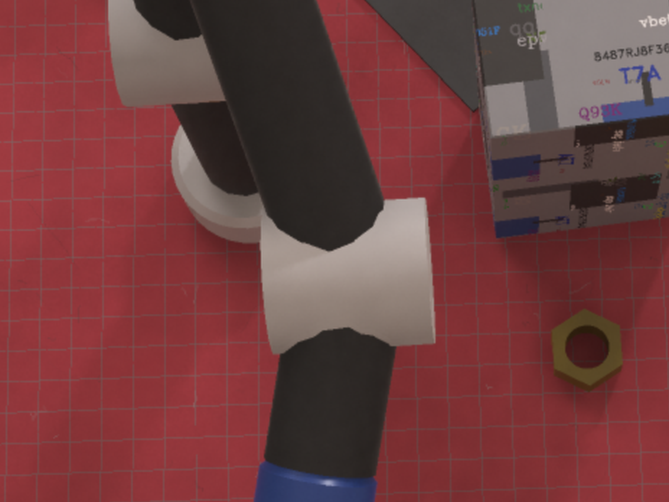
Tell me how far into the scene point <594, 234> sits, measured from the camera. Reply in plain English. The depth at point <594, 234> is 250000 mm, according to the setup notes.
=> Roughly 1032 mm. The 250000 mm figure must have the wrong number or unit.
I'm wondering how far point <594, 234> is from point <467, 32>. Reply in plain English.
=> It's about 120 mm.
